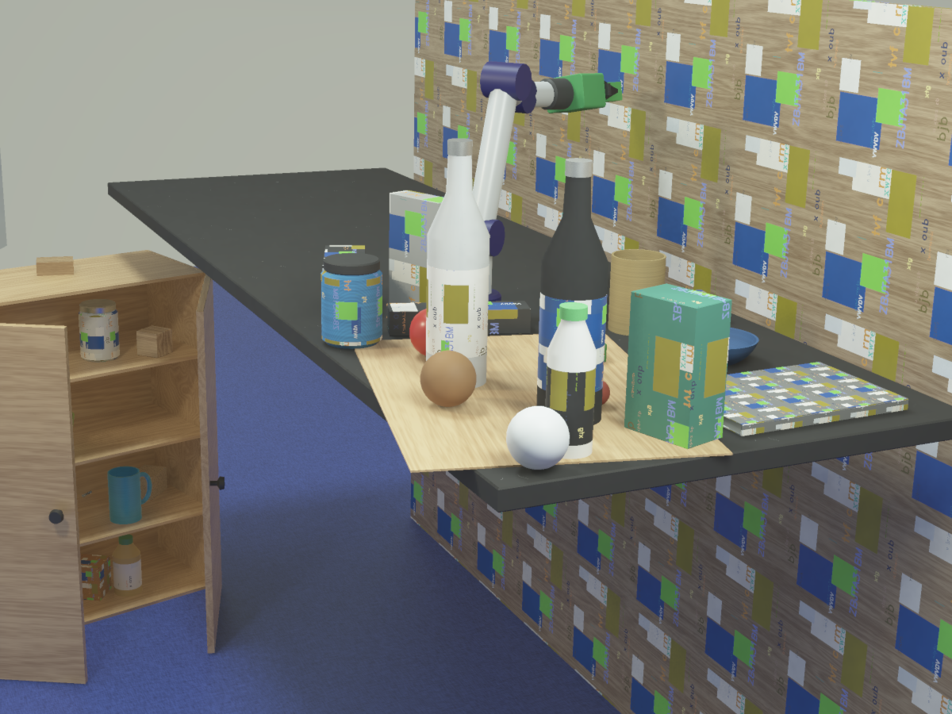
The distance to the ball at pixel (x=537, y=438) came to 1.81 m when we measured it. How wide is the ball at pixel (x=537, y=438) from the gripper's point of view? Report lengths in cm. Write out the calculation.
Depth ≈ 181.0 cm (from the question)
Edges: (506, 437), (569, 437)
Apparent span = 569 - 506 = 63 px
Focal length ≈ 1490 px
Physical span = depth · apparent span / focal length = 181.0 · 63 / 1490 = 7.7 cm
